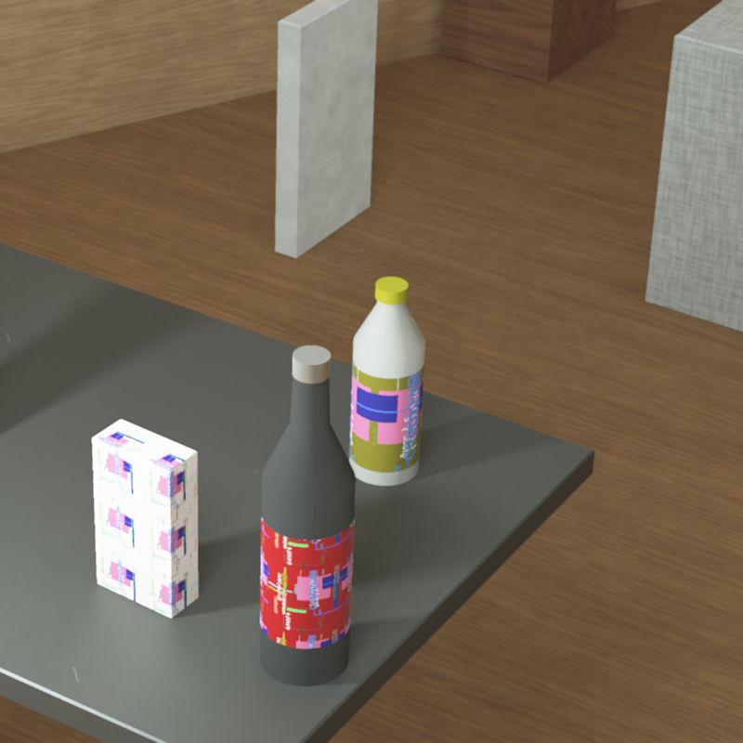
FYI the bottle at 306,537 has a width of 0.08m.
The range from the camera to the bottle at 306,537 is 1.97m.
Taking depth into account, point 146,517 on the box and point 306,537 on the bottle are 0.19m apart.
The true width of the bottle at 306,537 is 0.08m.
